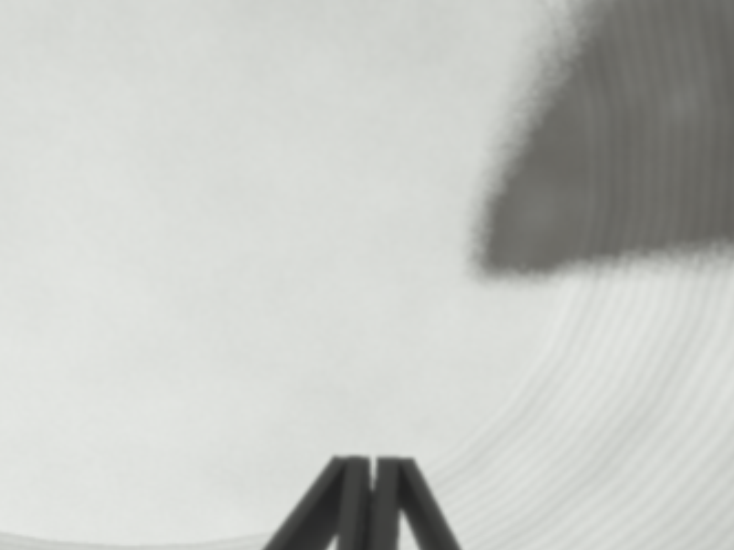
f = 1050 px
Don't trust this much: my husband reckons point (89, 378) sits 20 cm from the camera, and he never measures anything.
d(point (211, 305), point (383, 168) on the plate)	3 cm
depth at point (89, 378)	14 cm
